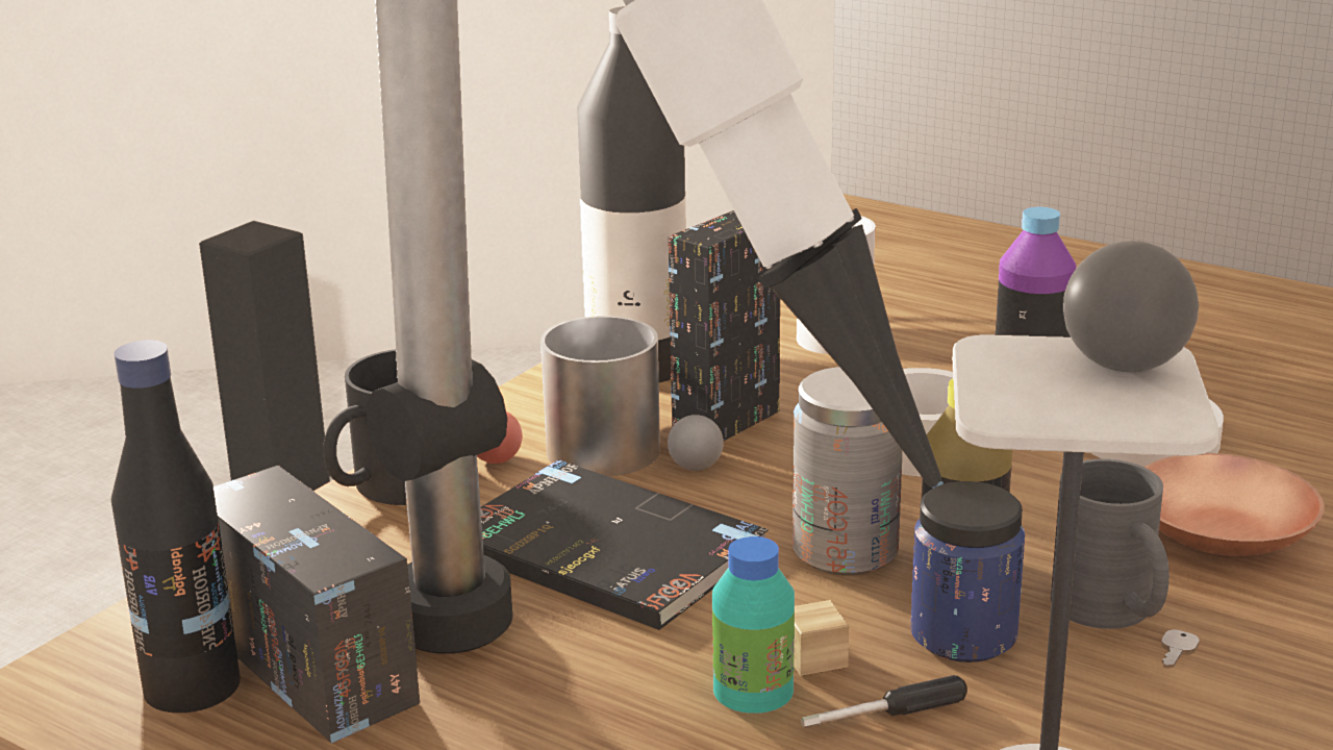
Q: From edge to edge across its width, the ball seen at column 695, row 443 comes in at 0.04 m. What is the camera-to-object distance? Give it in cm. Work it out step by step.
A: Real size = 4.0 cm (from the question)
Opposite edges: (675, 462), (714, 423)
Size in the image = √((714 − 675)² + (462 − 423)²) = 55 px
Focal length ≈ 1800 px
Depth = focal length × real size ÷ size in the image = 1800 × 4.0 ÷ 55 = 130.9 cm
